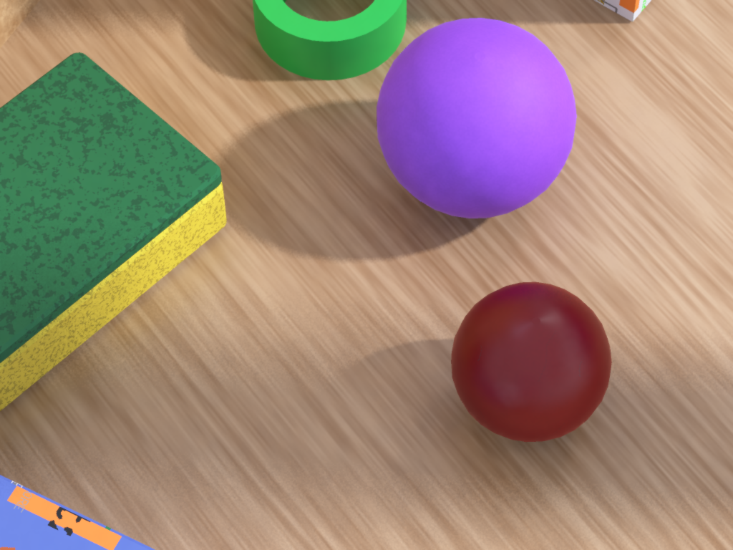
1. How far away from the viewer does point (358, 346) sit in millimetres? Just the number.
572
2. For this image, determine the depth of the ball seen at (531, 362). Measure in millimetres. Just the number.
523
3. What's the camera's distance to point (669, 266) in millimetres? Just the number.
585
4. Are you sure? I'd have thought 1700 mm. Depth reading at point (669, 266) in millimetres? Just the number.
585
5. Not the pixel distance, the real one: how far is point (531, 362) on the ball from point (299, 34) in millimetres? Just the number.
141
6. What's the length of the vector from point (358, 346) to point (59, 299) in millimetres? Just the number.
85
